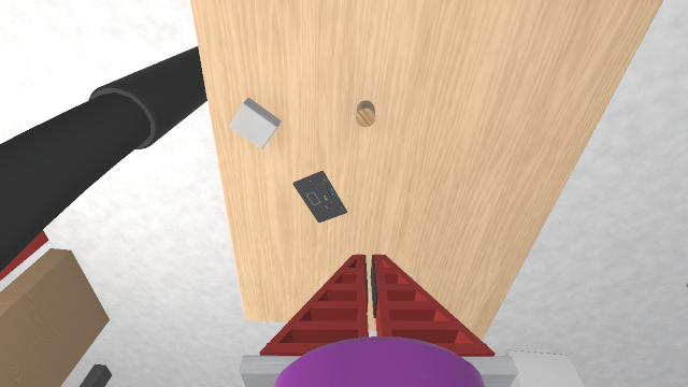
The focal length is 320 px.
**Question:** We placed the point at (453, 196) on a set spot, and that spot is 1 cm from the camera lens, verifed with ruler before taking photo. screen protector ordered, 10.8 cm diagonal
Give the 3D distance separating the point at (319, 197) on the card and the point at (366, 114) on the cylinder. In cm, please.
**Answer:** It comes to 16.3 cm.

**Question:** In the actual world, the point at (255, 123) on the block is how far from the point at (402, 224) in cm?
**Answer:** It comes to 27.7 cm.

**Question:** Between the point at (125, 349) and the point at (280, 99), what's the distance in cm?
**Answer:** Roughly 236.6 cm in a straight line.

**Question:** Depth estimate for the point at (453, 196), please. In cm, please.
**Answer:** 1 cm can't be right. It looks like about 49.4 cm.

